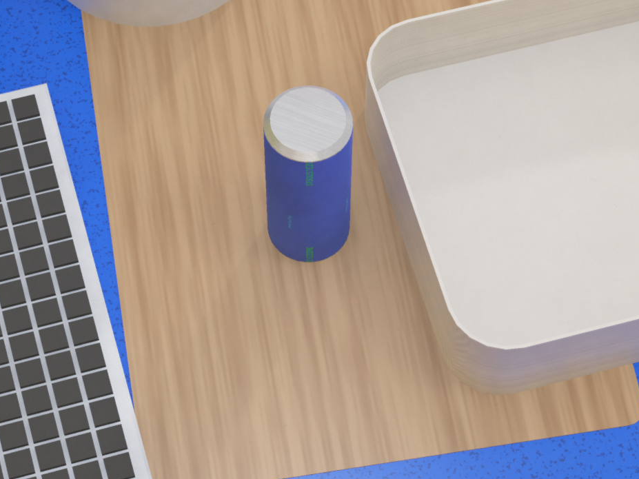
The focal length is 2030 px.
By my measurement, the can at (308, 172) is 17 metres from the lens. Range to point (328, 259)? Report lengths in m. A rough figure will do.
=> 1.3 metres
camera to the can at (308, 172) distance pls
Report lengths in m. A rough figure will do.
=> It looks closer to 1.2 metres, so I'd double-check that 17 metres.
